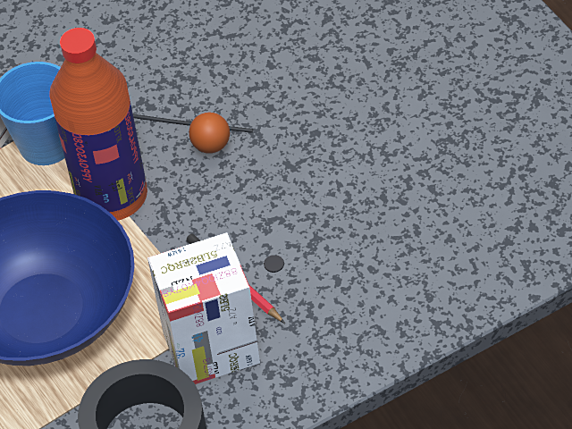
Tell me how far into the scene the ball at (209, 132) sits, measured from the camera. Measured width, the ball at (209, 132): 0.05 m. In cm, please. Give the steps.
Real size ≈ 5.0 cm (given)
Edges: (189, 133), (229, 133)
Size in the image = 229 - 189 = 40 px
Focal length ≈ 1860 px
Distance from the camera = focal length * real size / size in the image = 1860 * 5.0 / 40 = 232.5 cm
